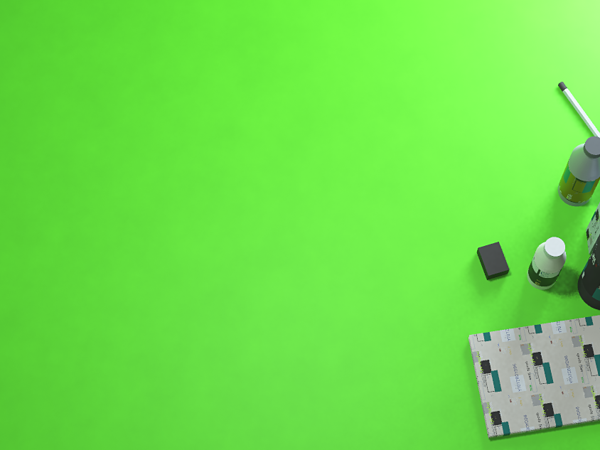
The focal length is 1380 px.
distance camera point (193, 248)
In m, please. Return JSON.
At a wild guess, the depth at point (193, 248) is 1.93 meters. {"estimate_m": 2.15}
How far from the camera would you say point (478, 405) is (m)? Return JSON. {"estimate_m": 2.06}
